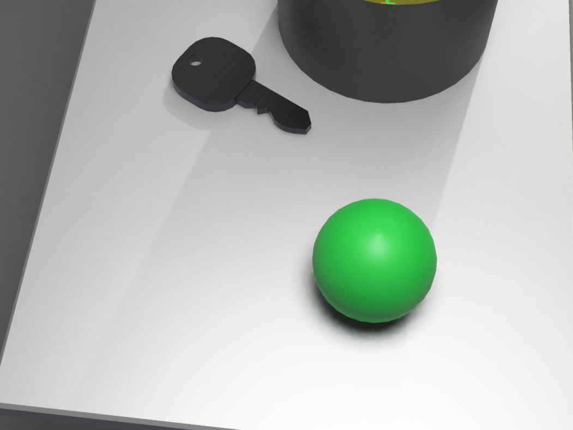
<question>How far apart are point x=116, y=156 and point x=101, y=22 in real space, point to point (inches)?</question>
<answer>1.8 in</answer>
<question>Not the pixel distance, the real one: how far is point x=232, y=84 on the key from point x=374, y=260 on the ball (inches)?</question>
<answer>3 in</answer>
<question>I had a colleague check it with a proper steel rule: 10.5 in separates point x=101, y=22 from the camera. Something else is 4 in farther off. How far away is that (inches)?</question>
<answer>14.5 in</answer>
